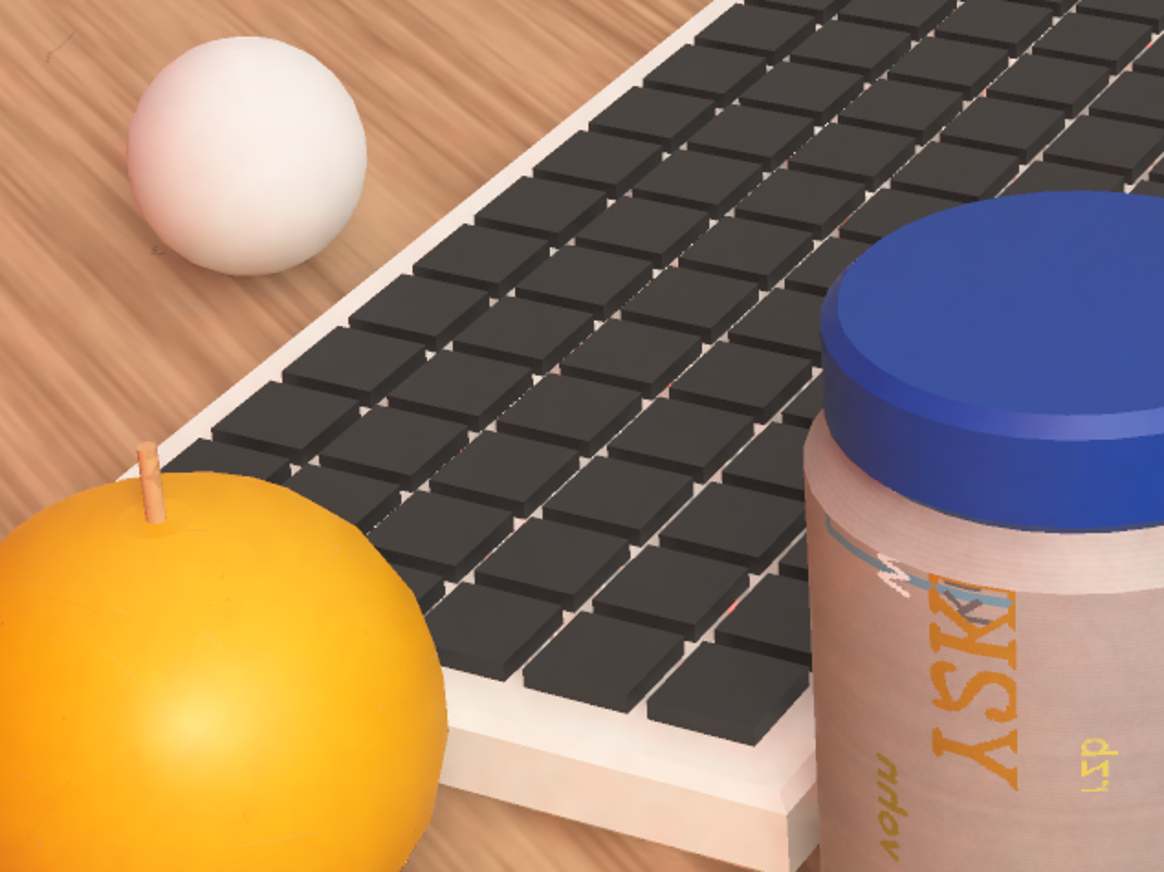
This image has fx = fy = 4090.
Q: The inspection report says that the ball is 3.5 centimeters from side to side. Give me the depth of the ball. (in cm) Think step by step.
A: Physical span ≈ 3.5 cm, as given
Opposite edges: (127, 156), (365, 156)
Span in pixels = 365 - 127 = 238 px
Depth = focal length · physical span / span in pixels = 4090 · 3.5 / 238 = 60.1 cm
